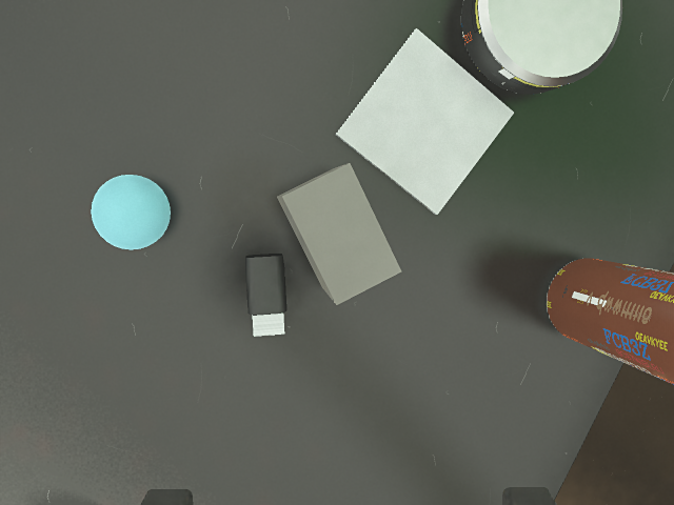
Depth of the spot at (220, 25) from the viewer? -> 13.2 in
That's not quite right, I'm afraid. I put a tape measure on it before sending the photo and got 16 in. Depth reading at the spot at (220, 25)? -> 16 in
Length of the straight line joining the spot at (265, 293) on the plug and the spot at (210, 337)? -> 2.2 in
